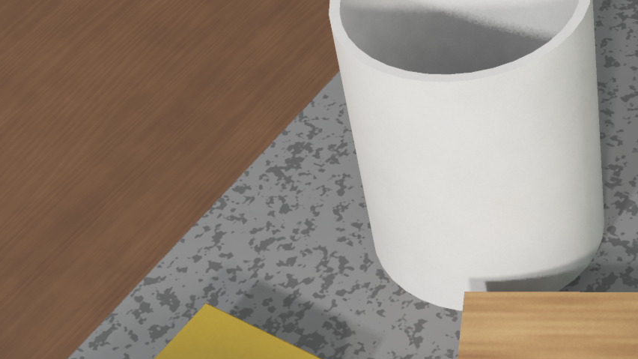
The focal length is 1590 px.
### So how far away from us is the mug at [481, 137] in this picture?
43.3 cm, roughly.

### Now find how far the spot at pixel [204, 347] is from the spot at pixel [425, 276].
Approximately 7 cm.

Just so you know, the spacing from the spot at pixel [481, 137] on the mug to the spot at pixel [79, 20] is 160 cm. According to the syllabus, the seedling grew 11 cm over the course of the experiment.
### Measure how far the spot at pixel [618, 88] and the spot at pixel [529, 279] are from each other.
10 cm

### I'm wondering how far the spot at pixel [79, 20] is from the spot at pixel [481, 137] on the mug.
According to the information above, 160 cm.

